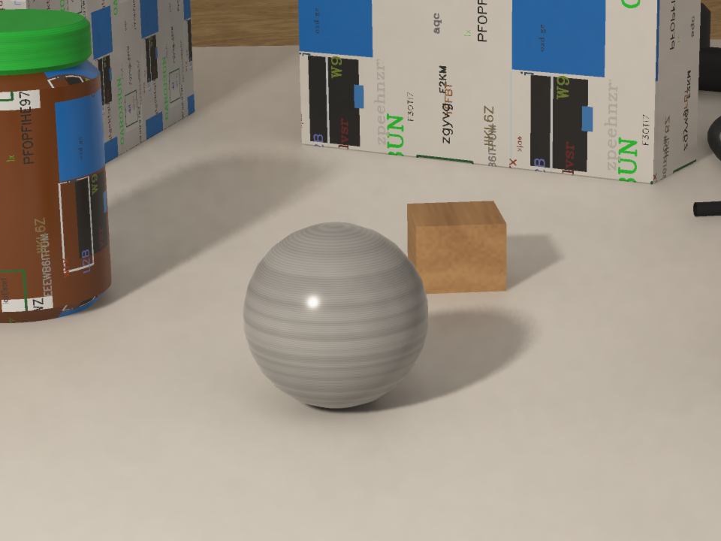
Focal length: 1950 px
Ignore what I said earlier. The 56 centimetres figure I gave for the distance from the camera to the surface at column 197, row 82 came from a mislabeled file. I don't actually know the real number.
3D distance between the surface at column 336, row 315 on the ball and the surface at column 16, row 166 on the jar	16.1 centimetres
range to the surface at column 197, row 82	116.8 centimetres
